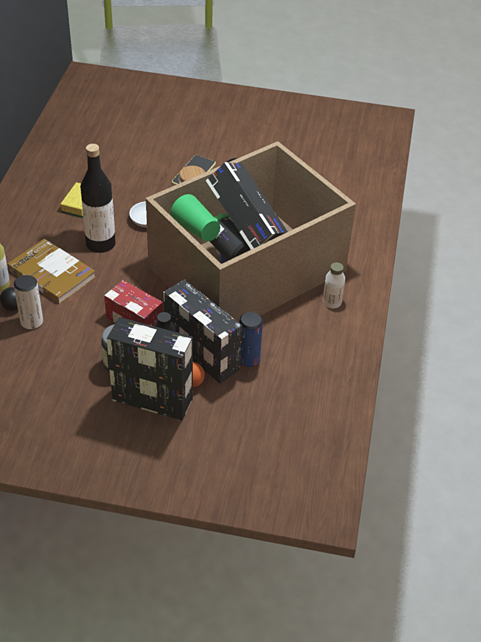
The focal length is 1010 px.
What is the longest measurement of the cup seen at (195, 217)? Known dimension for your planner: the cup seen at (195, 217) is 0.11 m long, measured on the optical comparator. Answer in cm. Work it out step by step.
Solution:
Physical size = 11.0 cm (given)
So the length is 11.0 cm.
